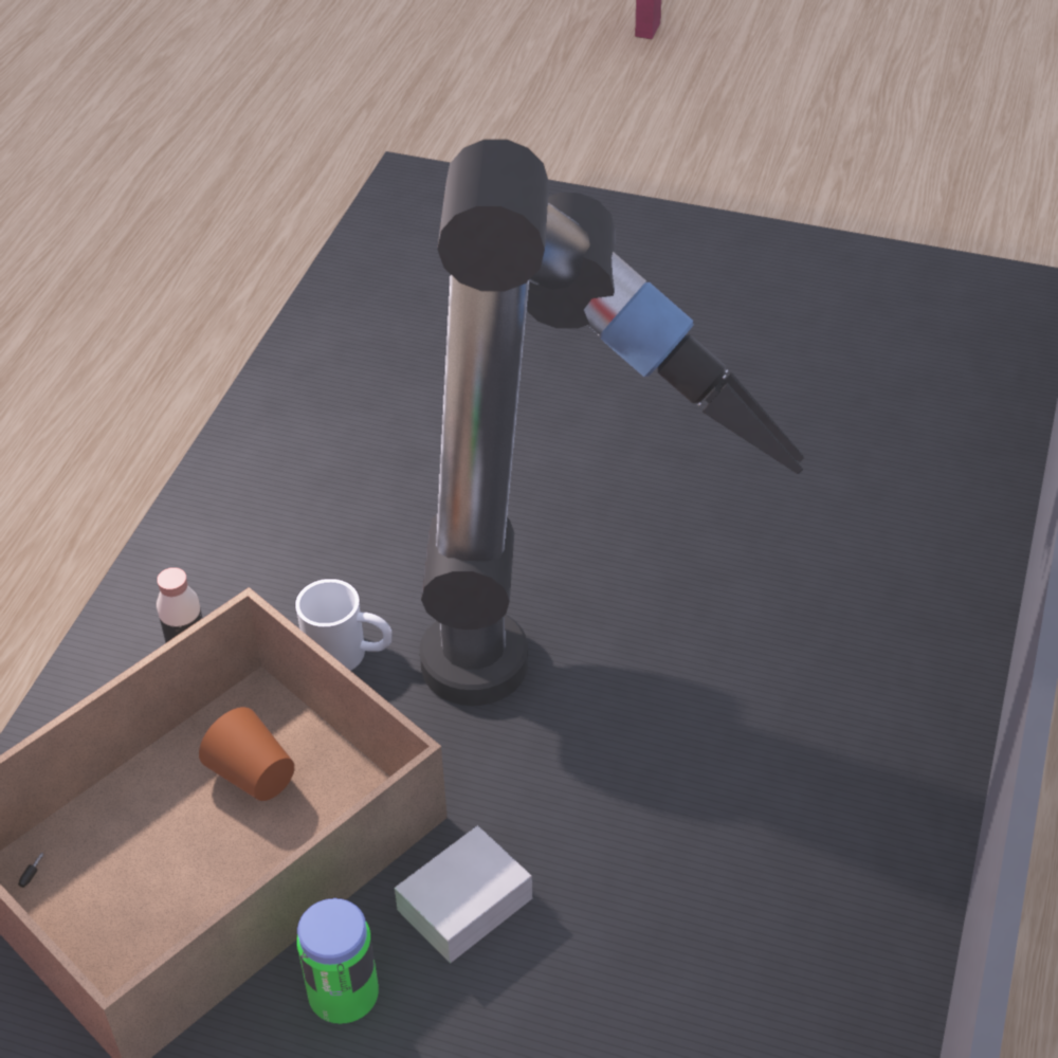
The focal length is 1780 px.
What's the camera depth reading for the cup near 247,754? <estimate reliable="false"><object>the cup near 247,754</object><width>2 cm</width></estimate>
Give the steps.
Real size ≈ 6.5 cm
Opposite edges: (225, 779), (271, 733)
Size in pixels = √((271 - 225)² + (779 - 733)²) = 65 px
Distance = focal length · real size / size in pixels = 1780 · 6.5 / 65 = 178.0 cm
